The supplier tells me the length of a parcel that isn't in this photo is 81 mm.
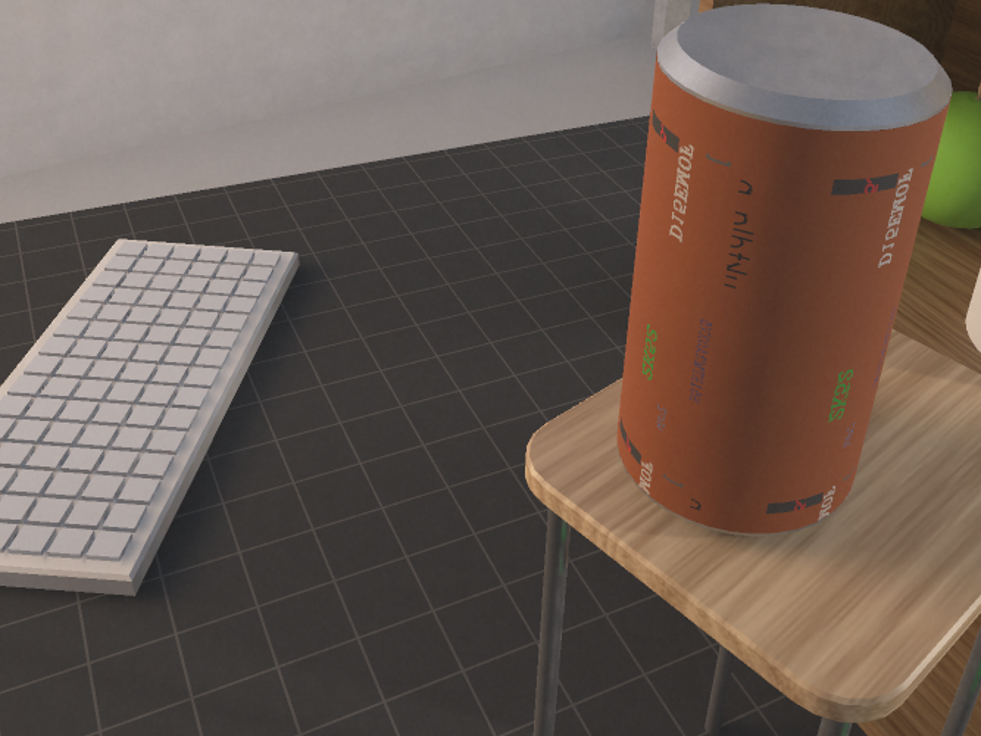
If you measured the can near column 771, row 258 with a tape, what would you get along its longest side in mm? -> 131
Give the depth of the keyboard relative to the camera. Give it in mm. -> 609
